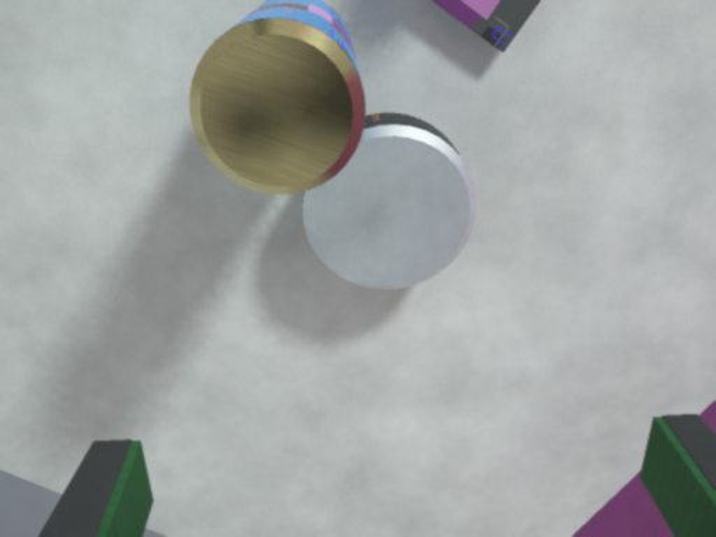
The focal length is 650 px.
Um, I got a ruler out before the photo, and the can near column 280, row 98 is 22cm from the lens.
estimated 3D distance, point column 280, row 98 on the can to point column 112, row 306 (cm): 26
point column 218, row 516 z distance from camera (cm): 51
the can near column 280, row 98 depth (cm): 22
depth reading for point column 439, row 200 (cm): 36
